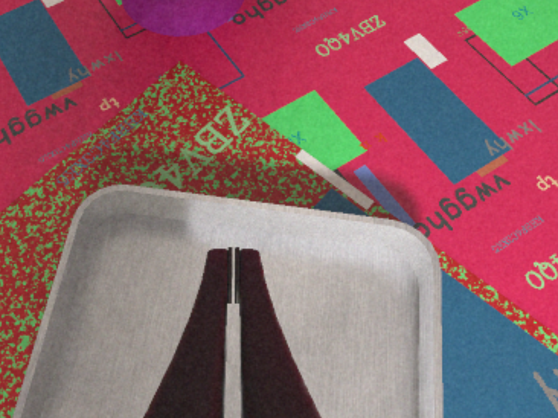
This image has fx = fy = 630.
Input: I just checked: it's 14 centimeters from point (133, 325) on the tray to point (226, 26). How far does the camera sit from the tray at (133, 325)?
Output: 21.5 centimeters from the camera.
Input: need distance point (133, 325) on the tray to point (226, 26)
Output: 14 centimeters
